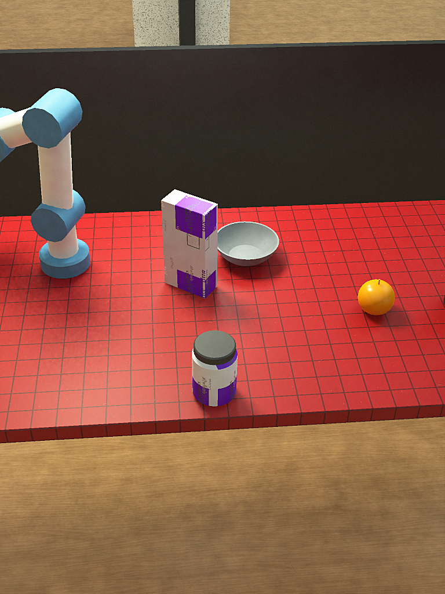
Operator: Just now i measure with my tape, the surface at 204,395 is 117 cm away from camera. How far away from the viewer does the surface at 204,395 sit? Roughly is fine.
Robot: 117 cm.
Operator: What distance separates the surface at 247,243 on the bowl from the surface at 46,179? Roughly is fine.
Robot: 41 cm.
